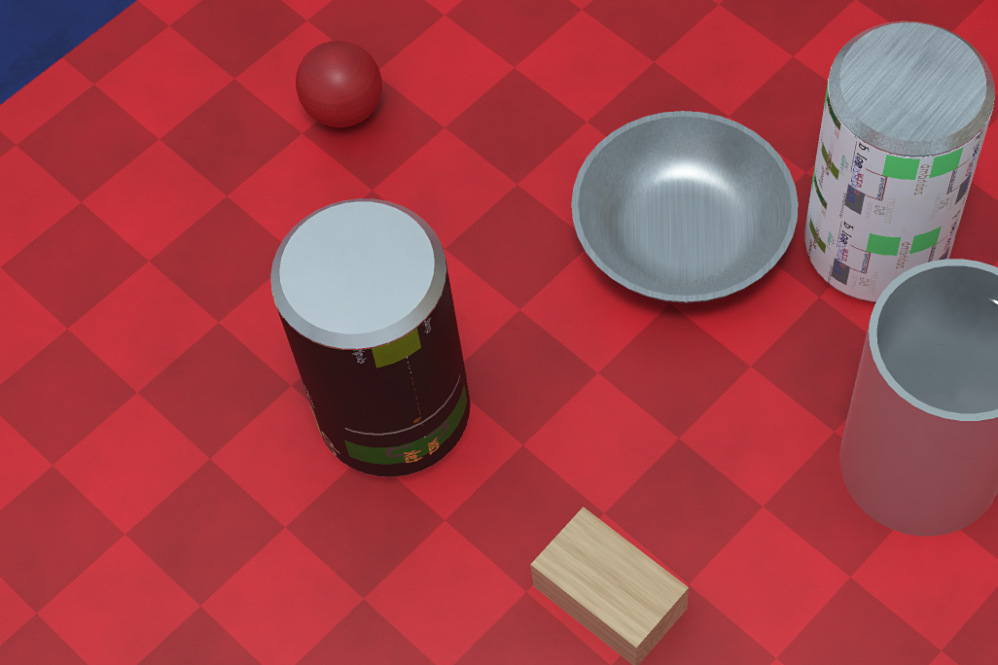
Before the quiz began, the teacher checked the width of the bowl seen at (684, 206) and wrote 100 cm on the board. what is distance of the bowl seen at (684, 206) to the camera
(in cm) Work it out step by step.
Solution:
100 cm can't be right, so I'll go by the picture.
Real span ≈ 10.0 cm
Edge pixels: (572, 207), (797, 207)
Apparent span = 797 - 572 = 225 px
Focal length ≈ 1820 px
Depth = focal length · real span / apparent span = 1820 · 10.0 / 225 = 80.9 cm
